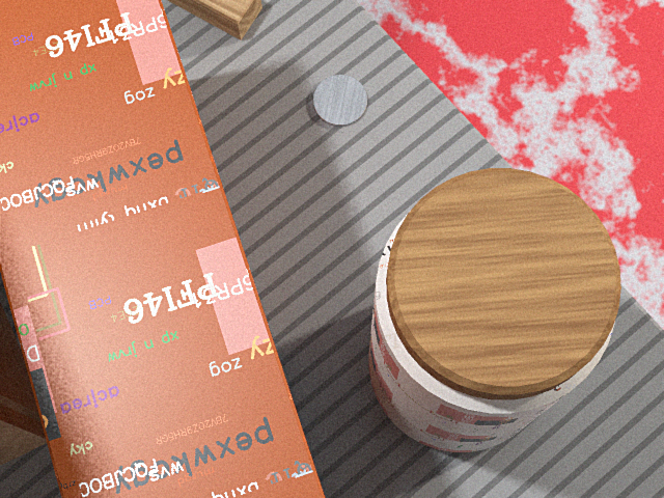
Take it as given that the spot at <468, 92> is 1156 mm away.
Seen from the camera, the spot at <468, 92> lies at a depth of 1156 mm.
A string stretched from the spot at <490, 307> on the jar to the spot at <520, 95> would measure 859 mm.
